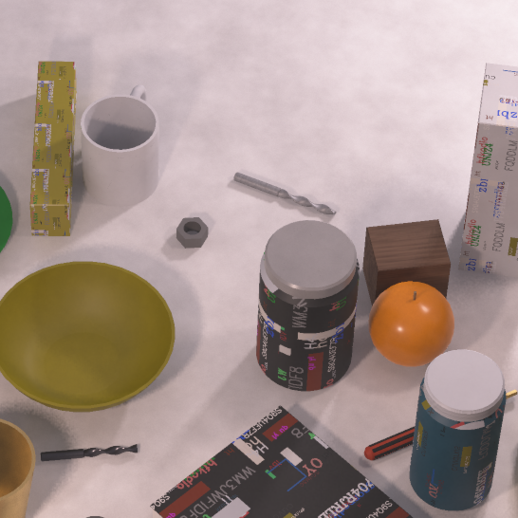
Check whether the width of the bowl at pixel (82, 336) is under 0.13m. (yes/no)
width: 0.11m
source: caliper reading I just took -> yes
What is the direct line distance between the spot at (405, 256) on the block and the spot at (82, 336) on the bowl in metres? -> approx. 0.22m
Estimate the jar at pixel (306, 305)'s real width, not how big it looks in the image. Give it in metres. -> approx. 0.06m
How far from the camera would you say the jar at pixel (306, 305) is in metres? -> approx. 1.61m
